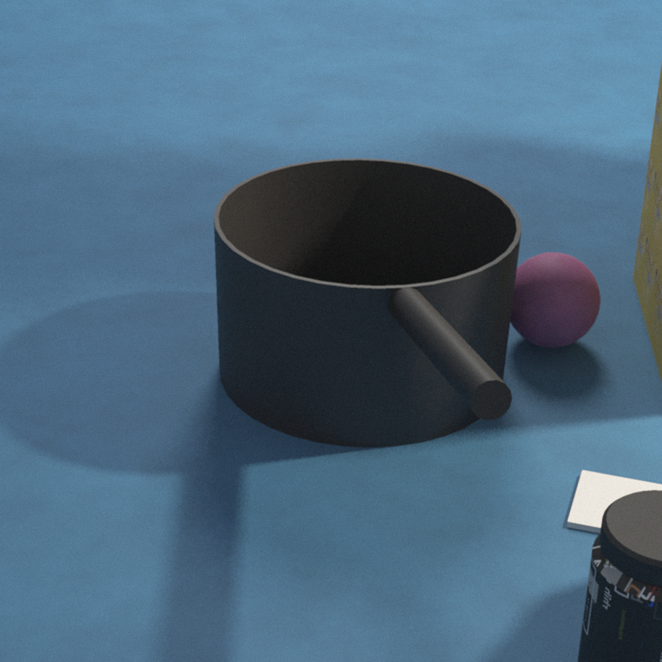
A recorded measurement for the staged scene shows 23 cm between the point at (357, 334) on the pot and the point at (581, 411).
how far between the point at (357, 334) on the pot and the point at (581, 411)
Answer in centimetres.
23
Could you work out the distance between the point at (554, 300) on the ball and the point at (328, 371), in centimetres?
24.4
